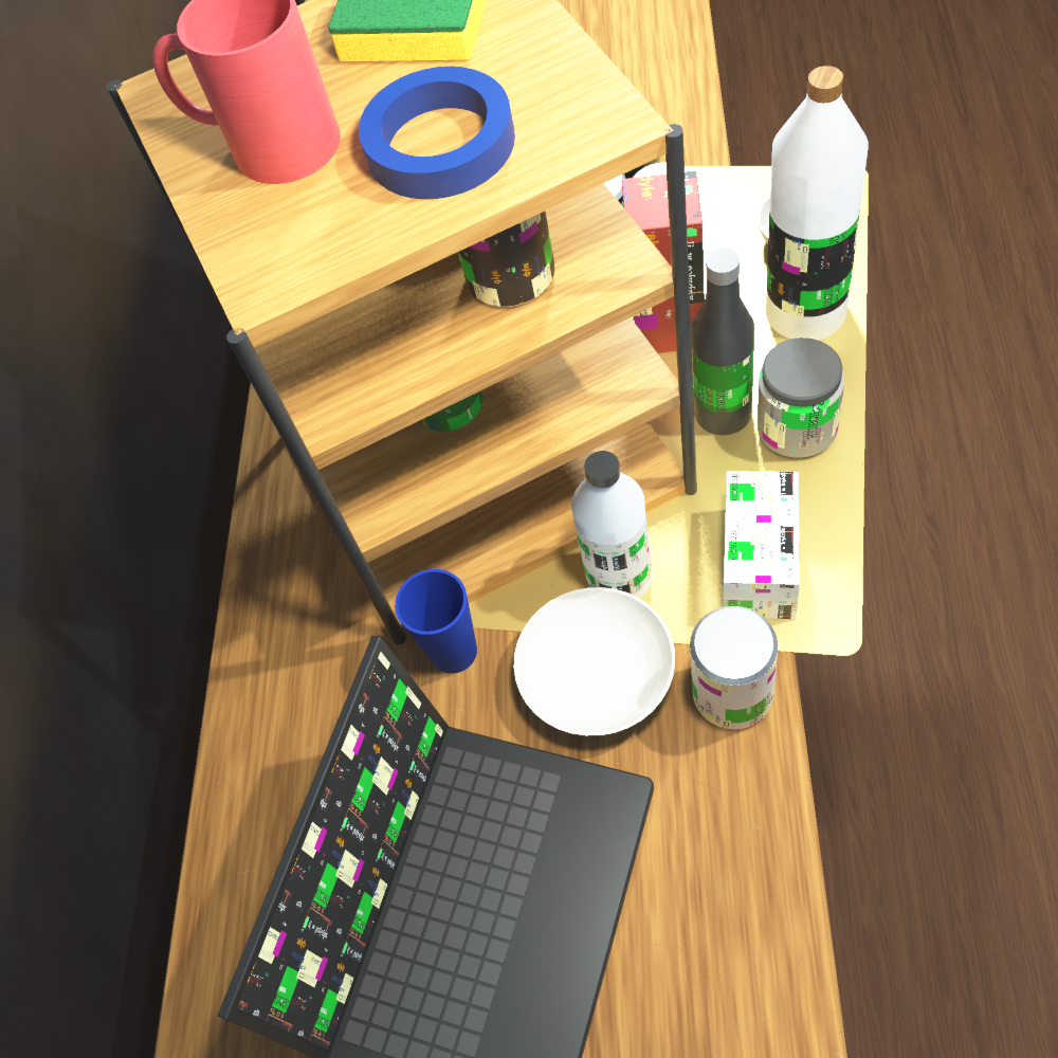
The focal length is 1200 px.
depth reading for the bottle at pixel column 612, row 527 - 1054 millimeters
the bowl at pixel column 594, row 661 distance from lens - 1144 millimeters
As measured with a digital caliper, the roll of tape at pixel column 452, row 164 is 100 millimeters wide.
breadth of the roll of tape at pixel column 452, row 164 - 100 millimeters
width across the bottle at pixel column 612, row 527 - 58 millimeters
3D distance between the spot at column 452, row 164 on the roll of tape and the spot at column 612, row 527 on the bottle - 349 millimeters
